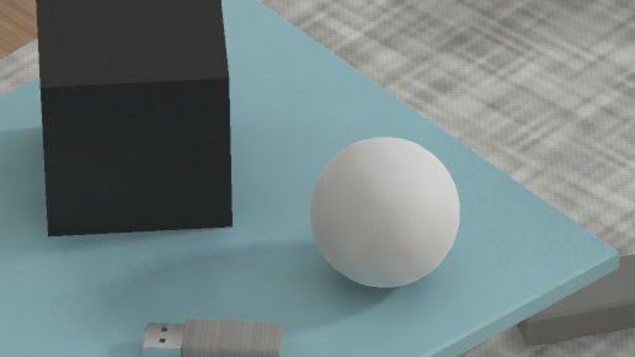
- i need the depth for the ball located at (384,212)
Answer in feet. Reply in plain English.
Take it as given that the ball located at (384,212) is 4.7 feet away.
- From what you told me, 4.7 feet.
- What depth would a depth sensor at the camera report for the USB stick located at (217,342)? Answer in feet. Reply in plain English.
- Depth: 4.7 feet.
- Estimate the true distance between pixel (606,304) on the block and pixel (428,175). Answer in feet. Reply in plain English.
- Straight line: 0.7 feet.
